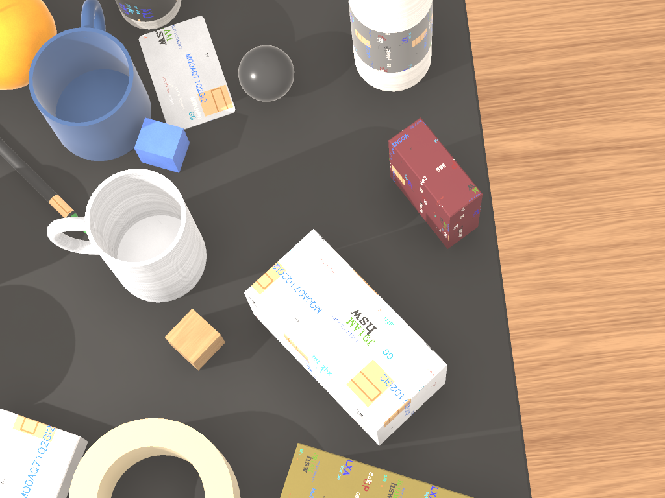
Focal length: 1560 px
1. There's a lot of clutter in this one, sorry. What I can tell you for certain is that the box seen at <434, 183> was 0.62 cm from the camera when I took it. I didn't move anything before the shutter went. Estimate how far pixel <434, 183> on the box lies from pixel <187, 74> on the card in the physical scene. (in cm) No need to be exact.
24 cm.
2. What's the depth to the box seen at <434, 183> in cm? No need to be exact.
It looks closer to 109 cm, so I'd double-check that 0.62 cm.
